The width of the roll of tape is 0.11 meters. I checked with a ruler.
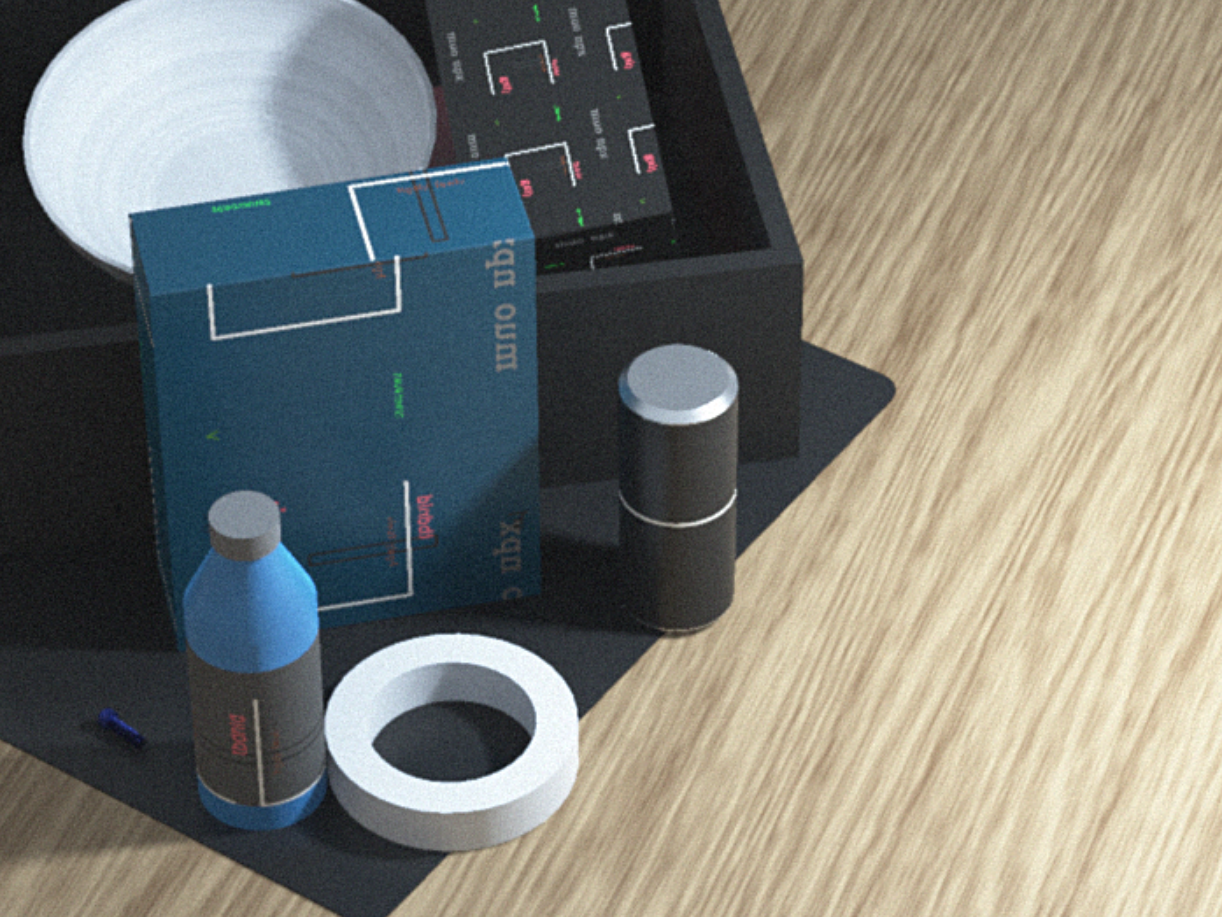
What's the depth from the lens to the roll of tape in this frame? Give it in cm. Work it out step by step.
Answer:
Real span ≈ 11.0 cm, as given
Opposite edges: (326, 742), (577, 742)
Span in pixels = 577 − 326 = 251 px
Focal length ≈ 5000 px
Distance from the camera = focal length × real span ÷ span in pixels = 5000 × 11.0 ÷ 251 = 219.1 cm
